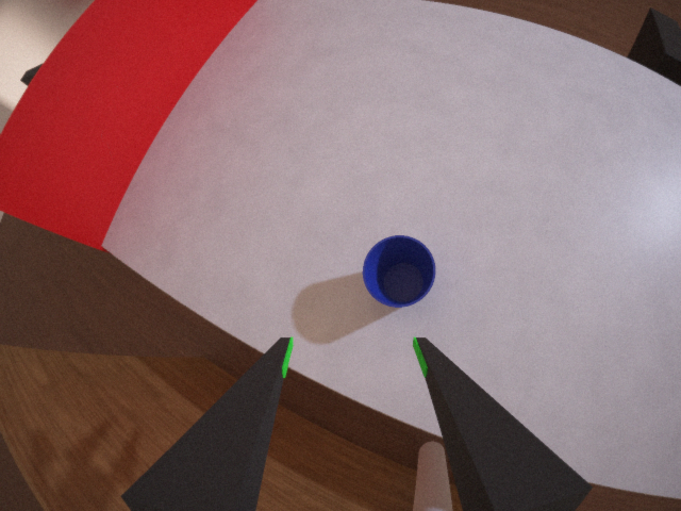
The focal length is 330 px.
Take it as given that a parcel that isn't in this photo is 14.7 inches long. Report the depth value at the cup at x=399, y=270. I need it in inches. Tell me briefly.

The depth of the cup at x=399, y=270 is 19.1 inches.

